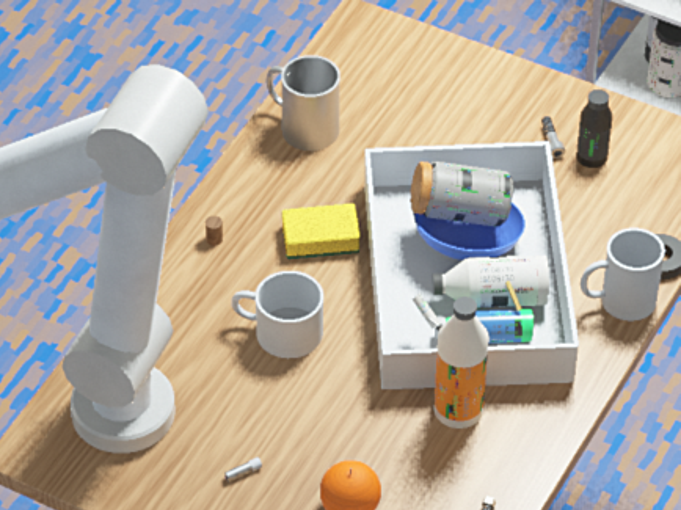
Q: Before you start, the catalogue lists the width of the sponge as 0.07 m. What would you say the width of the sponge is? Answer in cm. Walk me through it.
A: True size ≈ 7.0 cm (as stated)
No estimate is needed, so the answer is 7.0 cm.
